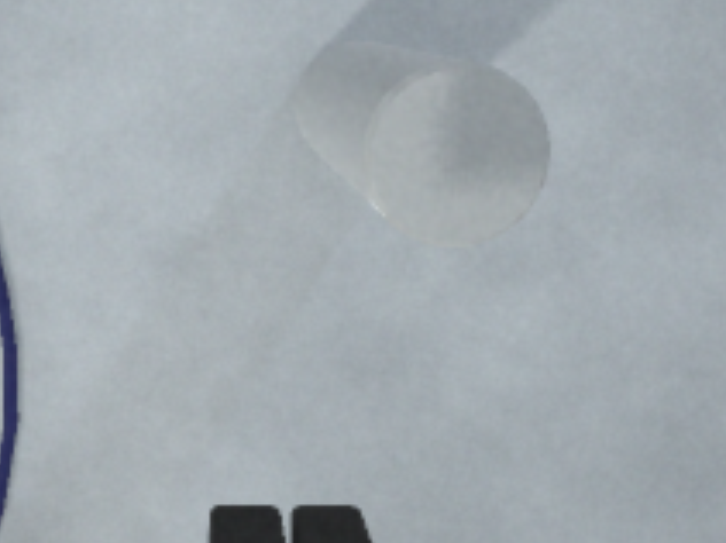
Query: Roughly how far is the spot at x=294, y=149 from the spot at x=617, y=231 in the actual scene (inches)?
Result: 3.4 inches
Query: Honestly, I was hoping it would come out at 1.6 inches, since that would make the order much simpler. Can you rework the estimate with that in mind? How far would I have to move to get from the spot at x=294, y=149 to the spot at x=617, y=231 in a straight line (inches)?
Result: 3.4 inches
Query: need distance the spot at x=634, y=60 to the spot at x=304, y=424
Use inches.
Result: 5 inches
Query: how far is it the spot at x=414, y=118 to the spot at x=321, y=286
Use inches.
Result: 4 inches
